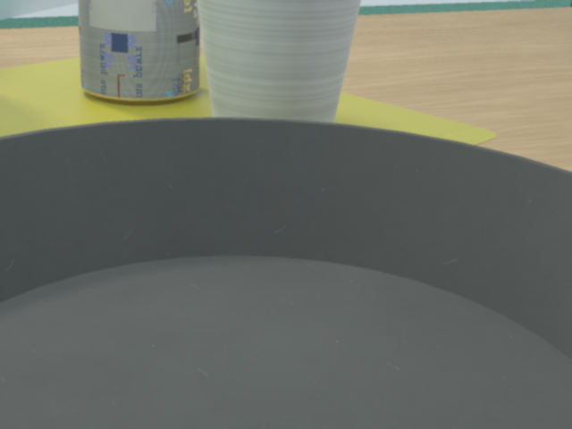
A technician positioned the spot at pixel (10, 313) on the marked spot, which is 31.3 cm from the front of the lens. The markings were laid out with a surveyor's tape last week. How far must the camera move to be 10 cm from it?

21.3 cm.

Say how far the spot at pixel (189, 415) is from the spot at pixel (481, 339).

10.5 cm.

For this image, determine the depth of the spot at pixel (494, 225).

34 cm.

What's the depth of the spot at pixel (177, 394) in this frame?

27.2 cm.

